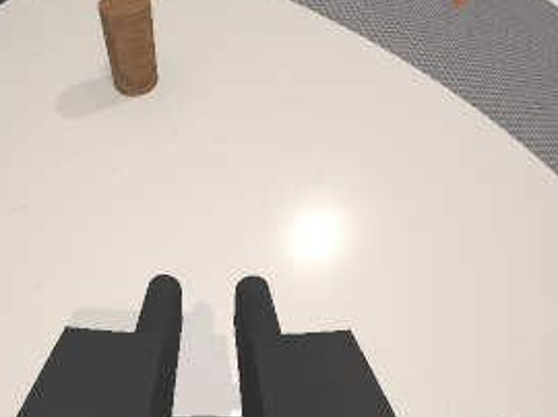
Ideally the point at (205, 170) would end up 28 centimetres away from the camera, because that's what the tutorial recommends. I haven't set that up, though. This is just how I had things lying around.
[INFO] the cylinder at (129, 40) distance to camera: 19 centimetres.
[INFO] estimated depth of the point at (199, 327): 17 centimetres.
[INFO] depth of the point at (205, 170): 21 centimetres.
